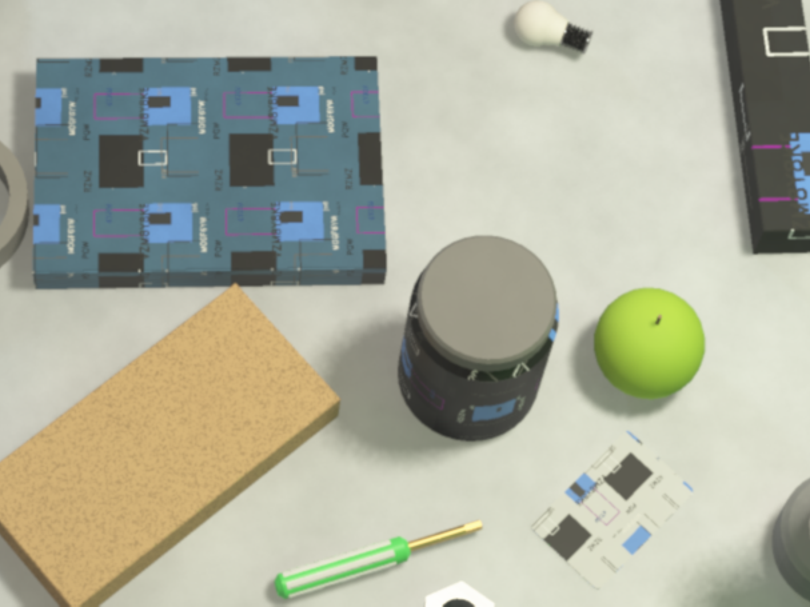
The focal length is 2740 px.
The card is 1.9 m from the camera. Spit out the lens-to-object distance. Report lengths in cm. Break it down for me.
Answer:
Distance = 190.0 cm (as stated)
Answer: 190.0 cm
